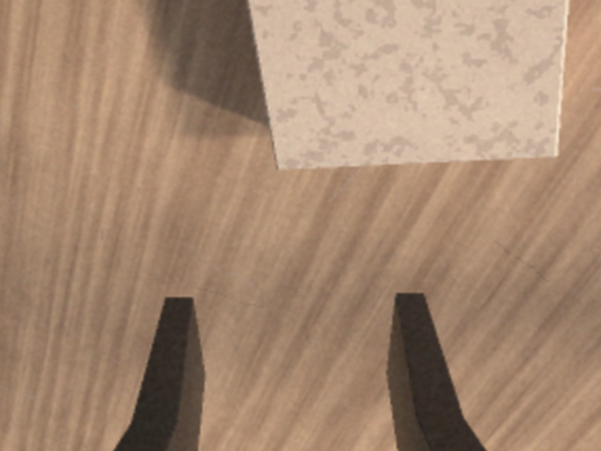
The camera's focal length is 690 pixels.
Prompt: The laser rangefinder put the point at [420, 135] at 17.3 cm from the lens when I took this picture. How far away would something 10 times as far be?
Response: 173 cm

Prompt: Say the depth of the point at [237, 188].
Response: 21.5 cm

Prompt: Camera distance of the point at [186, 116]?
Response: 20.2 cm

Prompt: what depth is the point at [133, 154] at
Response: 21.2 cm

